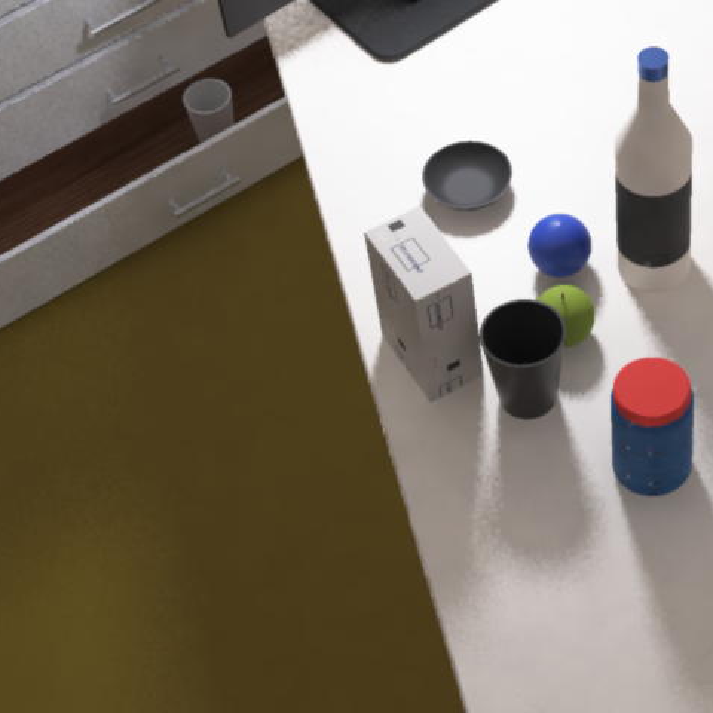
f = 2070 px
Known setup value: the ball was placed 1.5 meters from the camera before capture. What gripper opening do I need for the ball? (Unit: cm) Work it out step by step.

Depth = 150.0 cm (from the question)
Opposite edges: (536, 268), (582, 222)
Size in the image = sqrt((582 - 536)^2 + (268 - 222)^2) = 65 px
Actual size = depth * size in the image / focal length = 150.0 * 65 / 2070 = 4.7 cm
